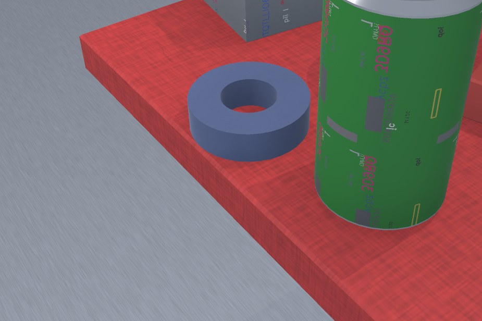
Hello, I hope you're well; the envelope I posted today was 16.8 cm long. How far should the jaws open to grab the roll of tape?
6.6 cm

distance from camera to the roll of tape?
35.6 cm

